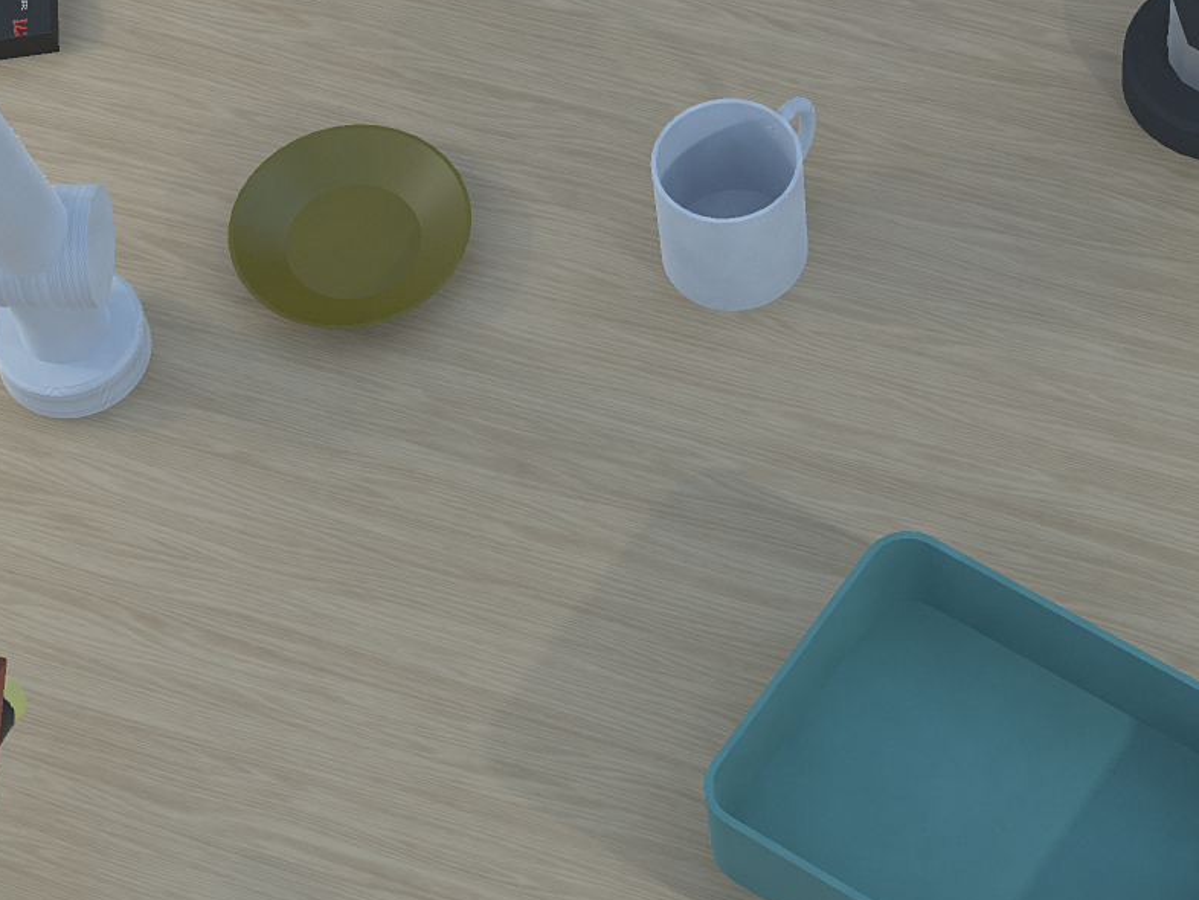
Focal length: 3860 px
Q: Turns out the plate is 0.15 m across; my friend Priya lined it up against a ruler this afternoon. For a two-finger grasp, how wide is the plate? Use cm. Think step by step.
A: Real span ≈ 15.0 cm (your figure)
Answer: 15.0 cm
